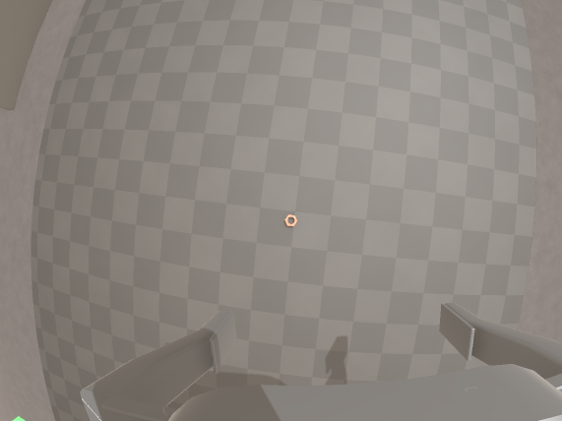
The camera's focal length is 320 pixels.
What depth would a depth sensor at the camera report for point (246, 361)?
about 11.6 in

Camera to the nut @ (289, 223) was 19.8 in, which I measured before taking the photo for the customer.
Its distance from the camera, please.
19.8 in

